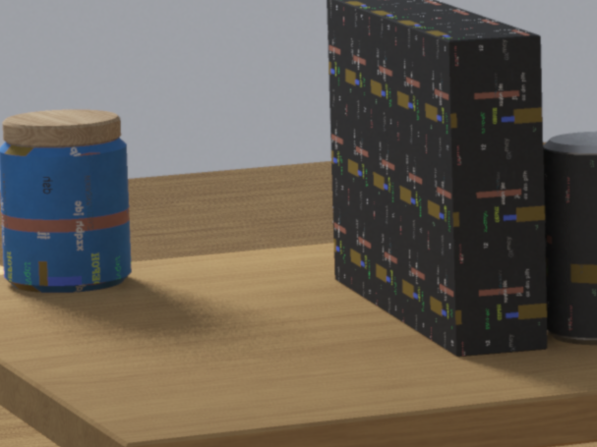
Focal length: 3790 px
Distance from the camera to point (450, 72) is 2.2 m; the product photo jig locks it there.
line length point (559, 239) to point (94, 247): 0.4 m.
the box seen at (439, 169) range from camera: 2.2 m.
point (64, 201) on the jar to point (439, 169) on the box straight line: 0.3 m.
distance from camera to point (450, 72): 2.2 m.
